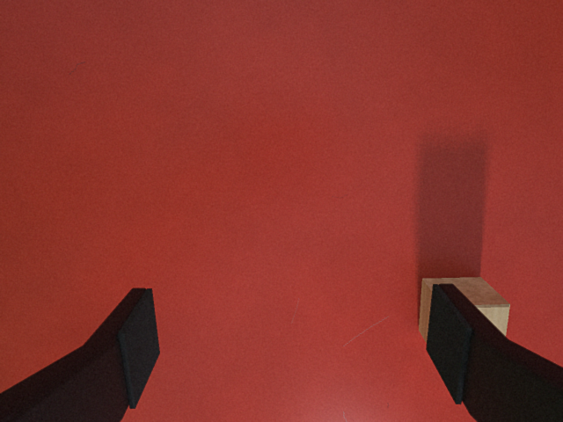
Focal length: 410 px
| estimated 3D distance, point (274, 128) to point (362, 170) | 5 cm |
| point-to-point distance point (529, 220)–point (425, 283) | 7 cm |
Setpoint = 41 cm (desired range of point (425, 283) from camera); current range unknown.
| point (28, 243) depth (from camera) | 23 cm |
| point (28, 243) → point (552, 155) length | 29 cm |
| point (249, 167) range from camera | 22 cm |
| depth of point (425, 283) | 23 cm |
